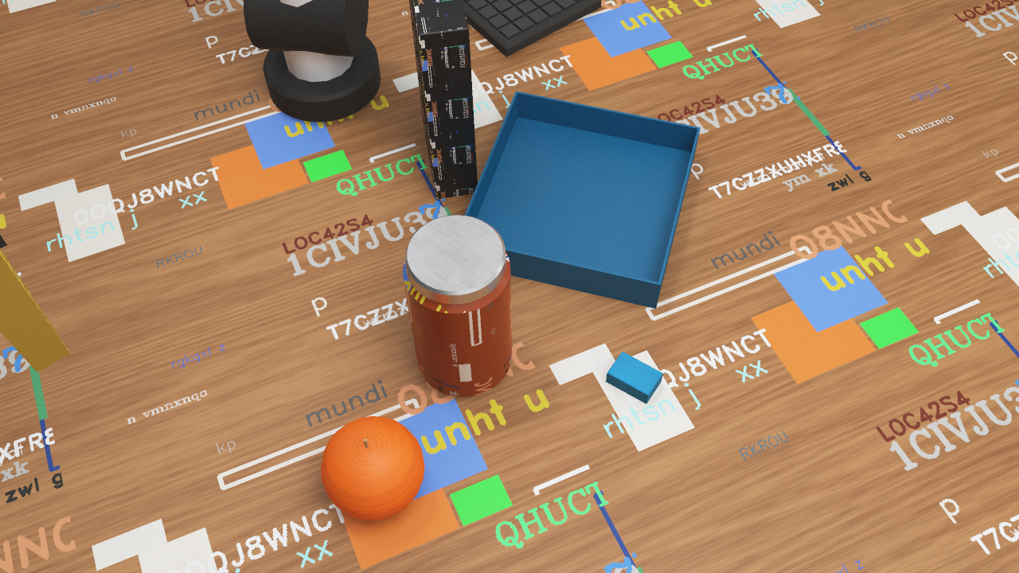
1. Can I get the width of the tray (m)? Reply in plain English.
That'd be about 0.186 m.
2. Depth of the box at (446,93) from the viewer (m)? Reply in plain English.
Maybe 0.828 m.
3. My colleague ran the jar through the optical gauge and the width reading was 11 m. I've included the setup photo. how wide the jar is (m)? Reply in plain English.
That 11 m doesn't fit this picture. I'd estimate 0.075 m.
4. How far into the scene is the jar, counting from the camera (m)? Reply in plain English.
About 0.706 m.
